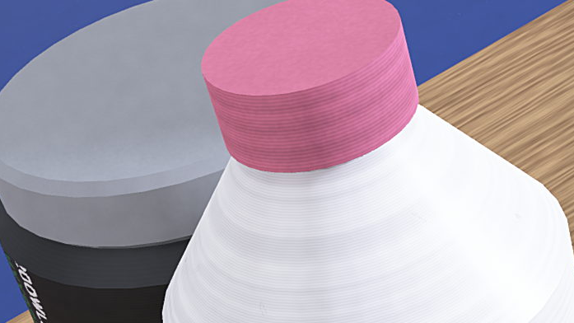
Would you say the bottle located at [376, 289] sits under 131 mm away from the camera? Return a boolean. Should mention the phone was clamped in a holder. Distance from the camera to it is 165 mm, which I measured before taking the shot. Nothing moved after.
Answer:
False.
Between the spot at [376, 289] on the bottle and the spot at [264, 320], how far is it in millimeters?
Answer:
13
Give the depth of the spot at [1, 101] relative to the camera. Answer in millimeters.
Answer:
235
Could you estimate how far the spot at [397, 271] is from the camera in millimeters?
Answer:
165
